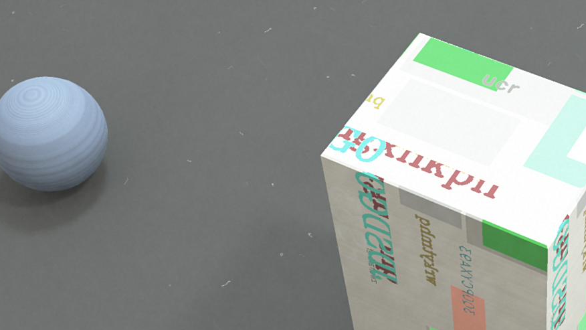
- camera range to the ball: 62.4 centimeters
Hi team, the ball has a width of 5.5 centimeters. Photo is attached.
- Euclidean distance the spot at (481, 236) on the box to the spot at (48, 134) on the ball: 26.6 centimeters
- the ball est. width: 5.5 centimeters
